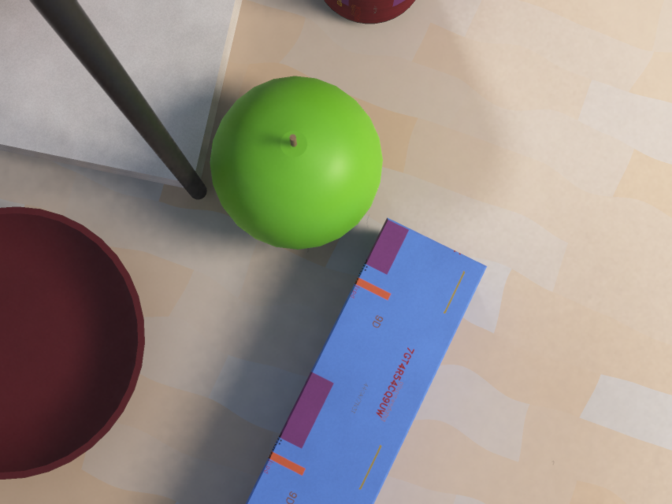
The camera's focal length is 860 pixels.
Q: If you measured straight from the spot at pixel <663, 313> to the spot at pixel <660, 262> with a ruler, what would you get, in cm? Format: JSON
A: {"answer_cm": 2.4}
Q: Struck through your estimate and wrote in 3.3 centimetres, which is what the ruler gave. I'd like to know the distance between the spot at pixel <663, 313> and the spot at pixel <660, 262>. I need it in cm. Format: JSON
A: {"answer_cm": 3.3}
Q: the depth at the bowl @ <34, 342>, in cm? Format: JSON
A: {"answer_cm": 54}
